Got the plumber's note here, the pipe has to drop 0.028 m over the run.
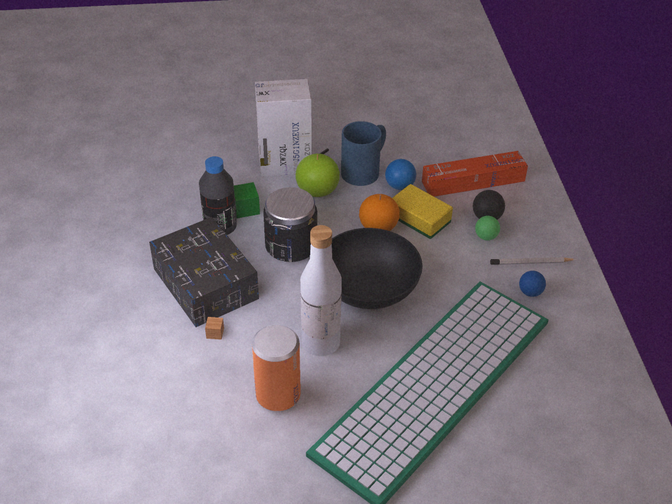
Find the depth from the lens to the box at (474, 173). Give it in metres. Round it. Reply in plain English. Somewhere near 1.7 m.
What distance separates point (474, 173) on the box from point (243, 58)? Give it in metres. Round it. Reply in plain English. About 0.6 m, straight-line.
